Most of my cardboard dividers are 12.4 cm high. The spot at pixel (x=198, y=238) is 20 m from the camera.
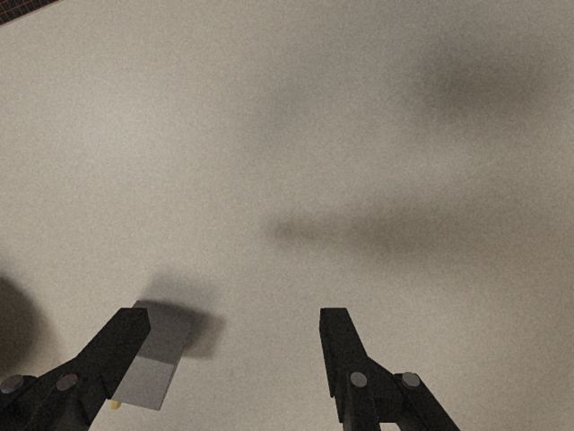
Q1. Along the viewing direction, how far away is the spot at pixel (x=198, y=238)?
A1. That 20 m doesn't fit this picture. I'd estimate 19.9 cm.

